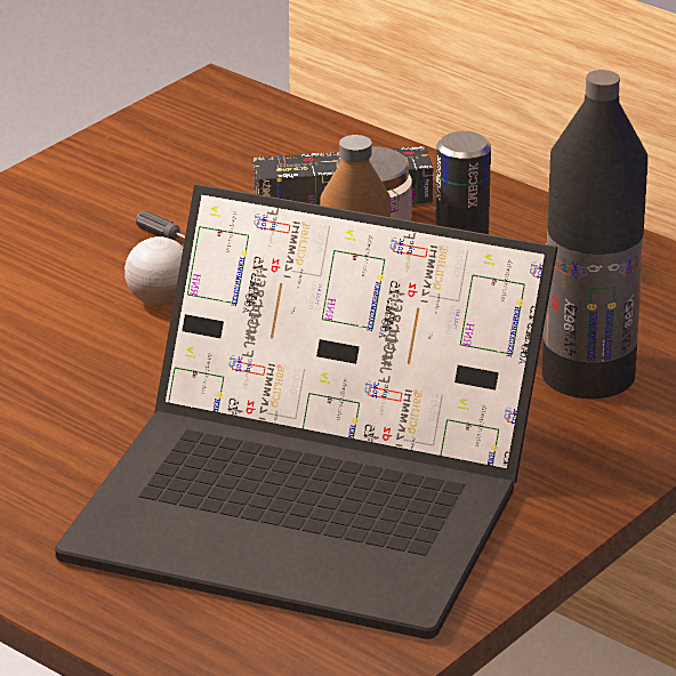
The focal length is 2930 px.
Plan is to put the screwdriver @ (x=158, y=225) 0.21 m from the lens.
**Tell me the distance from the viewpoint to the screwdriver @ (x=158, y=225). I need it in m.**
2.96 m

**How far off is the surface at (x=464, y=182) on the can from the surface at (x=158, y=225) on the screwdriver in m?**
0.33 m

